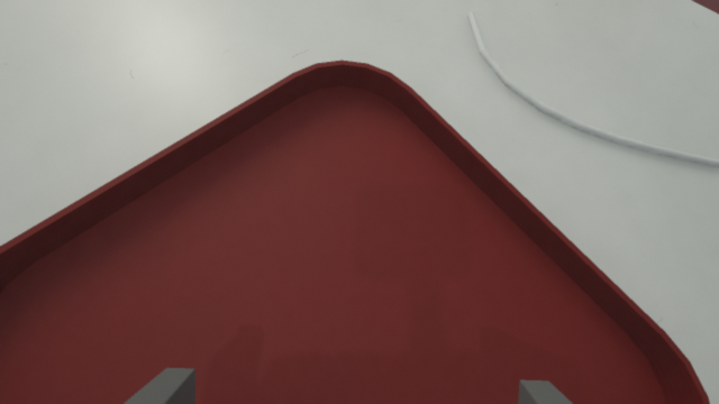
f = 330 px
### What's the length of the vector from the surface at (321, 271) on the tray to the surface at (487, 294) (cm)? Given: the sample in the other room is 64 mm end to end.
8.1 centimetres.

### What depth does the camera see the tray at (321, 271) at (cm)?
15.6 centimetres.

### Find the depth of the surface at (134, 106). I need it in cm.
17.9 centimetres.

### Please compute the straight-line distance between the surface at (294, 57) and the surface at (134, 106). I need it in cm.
9.2 centimetres.

